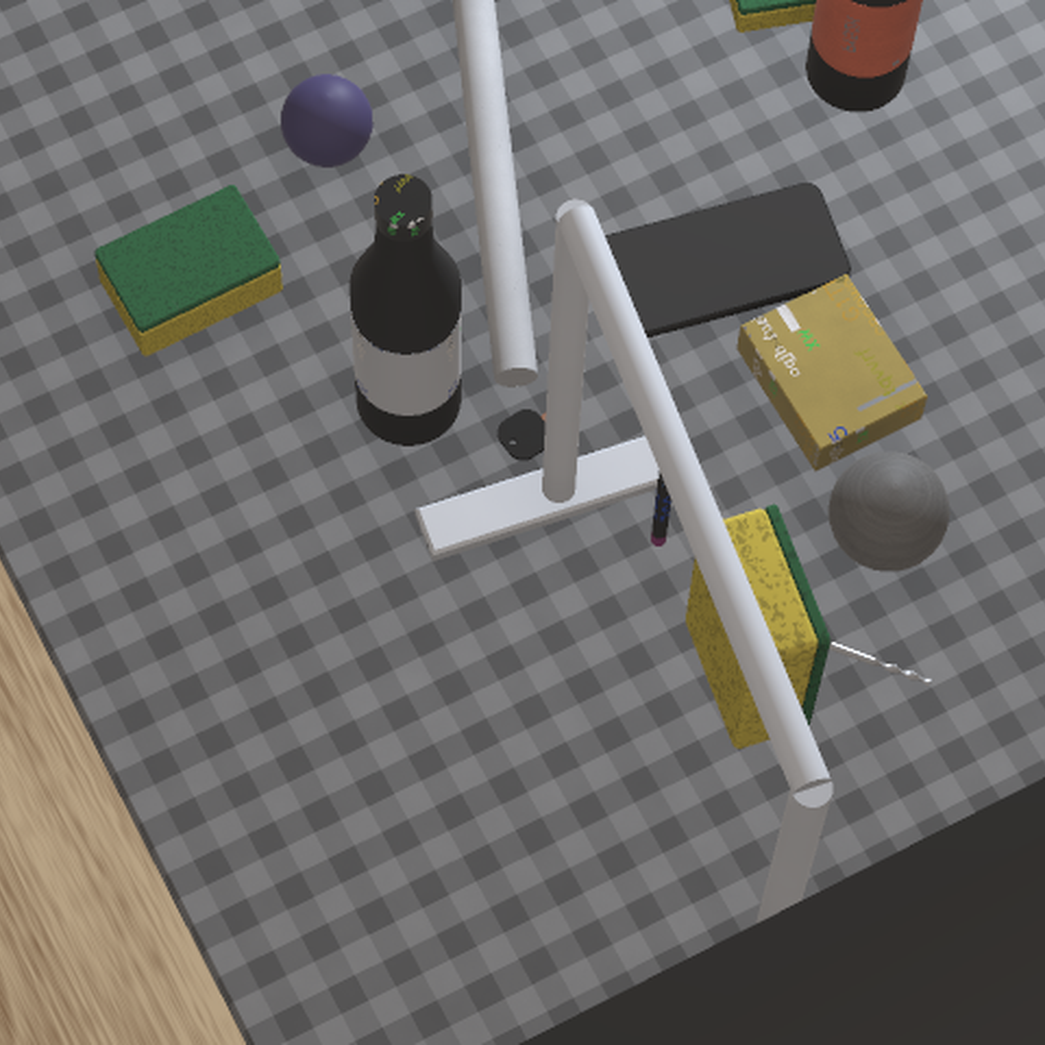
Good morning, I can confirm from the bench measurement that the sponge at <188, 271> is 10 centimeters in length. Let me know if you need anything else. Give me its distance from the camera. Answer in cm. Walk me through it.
Physical size: about 10.0 cm, as given
Edge pixels: (113, 306), (264, 233)
Size in pixels = sqrt((264 - 113)^2 + (306 - 233)^2) = 168 px
Focal length: about 3550 px
Distance = focal length * physical size / size in pixels = 3550 * 10.0 / 168 = 211.3 cm
